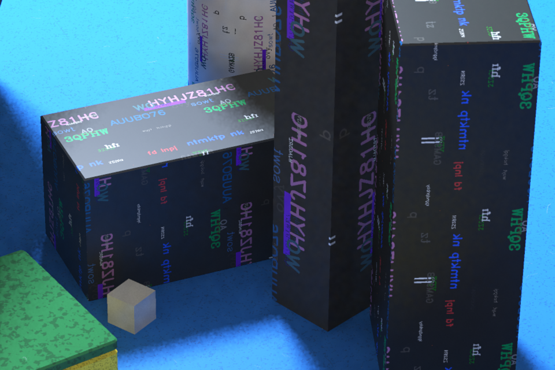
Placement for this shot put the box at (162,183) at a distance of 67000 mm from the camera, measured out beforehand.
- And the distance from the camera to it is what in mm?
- About 1243 mm, going by the photo. Is 67000 mm a typo?
